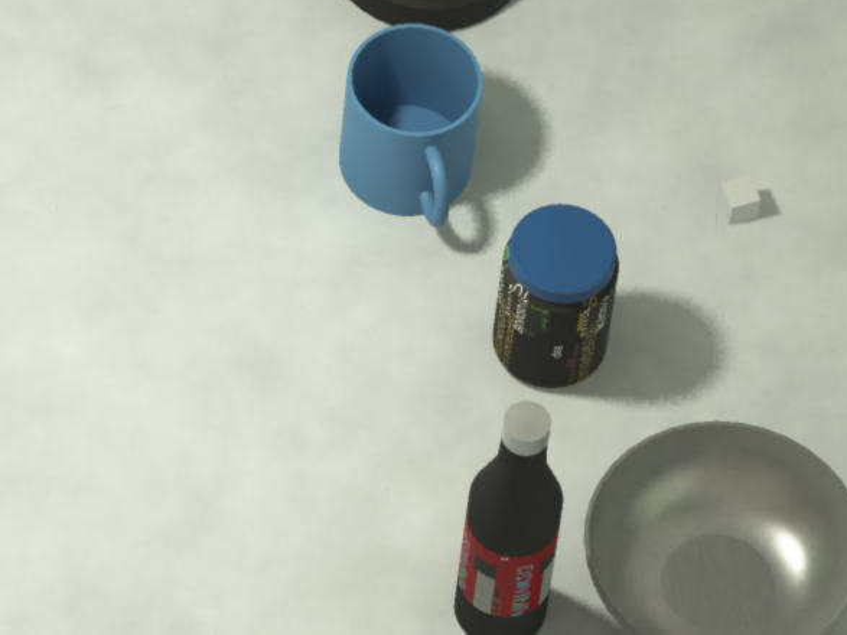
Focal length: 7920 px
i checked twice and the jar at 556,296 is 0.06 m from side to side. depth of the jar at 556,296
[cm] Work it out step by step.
True span = 6.0 cm (your figure)
Opposite edges: (499, 287), (612, 304)
Span in the image = √((612 − 499)² + (304 − 287)²) = 114 px
Depth = focal length × true span ÷ span in the image = 7920 × 6.0 ÷ 114 = 416.8 cm
